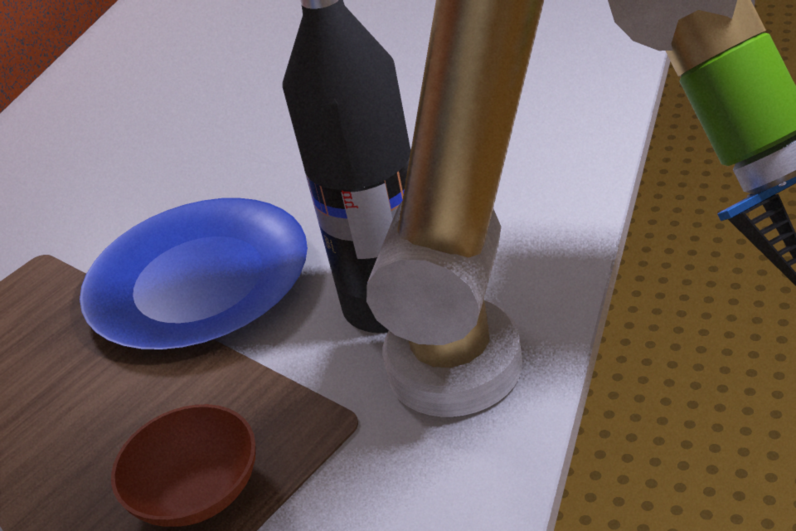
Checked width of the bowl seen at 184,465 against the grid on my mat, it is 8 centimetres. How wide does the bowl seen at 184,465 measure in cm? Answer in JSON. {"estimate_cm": 8}
